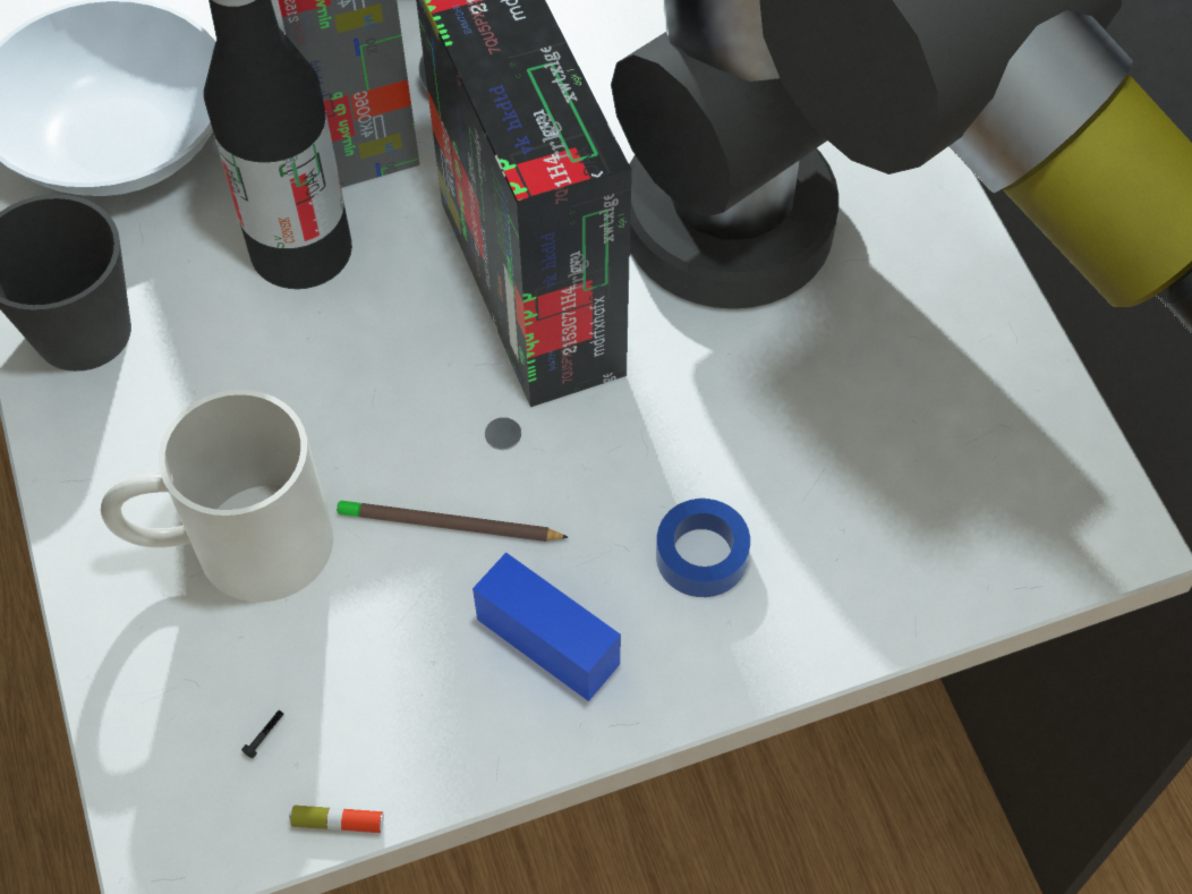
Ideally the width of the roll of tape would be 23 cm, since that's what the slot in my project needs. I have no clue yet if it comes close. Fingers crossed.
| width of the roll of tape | 5 cm |
